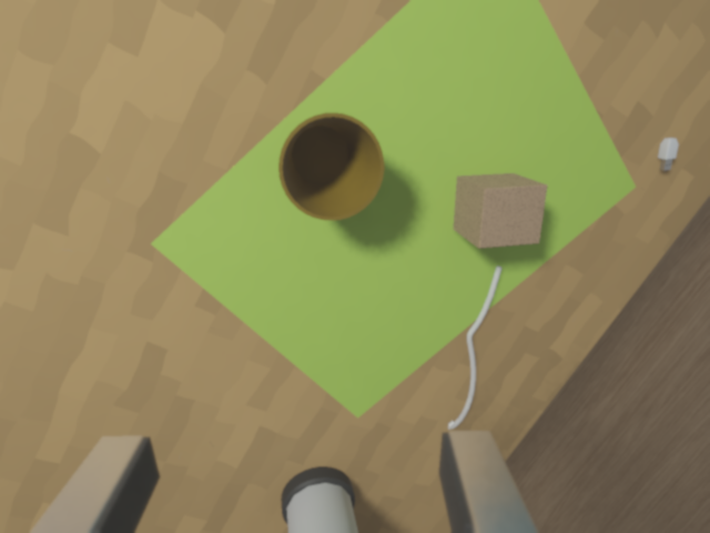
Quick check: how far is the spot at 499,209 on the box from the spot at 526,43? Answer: Just about 0.156 m.
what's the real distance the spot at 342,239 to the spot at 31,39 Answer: Somewhere around 0.293 m.
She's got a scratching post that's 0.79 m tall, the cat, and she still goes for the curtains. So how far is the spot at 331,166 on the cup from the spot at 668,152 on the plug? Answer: ~0.356 m
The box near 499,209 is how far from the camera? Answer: Depth: 0.407 m.
